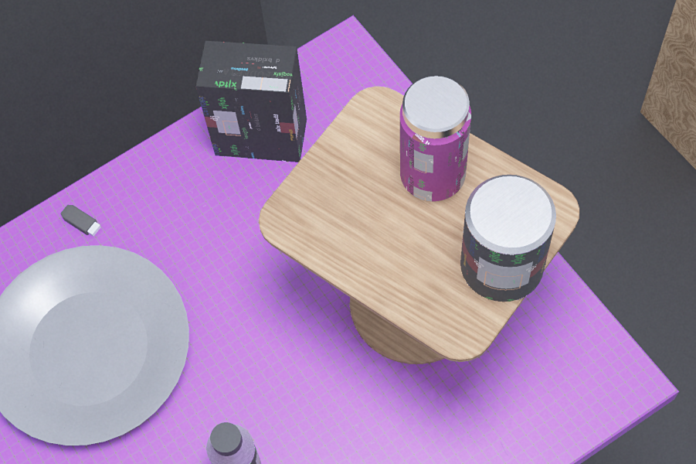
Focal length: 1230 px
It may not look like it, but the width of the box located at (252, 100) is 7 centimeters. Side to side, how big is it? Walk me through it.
Actual size: about 7.0 cm, as given
There's nothing to calculate: the width is 7.0 cm.
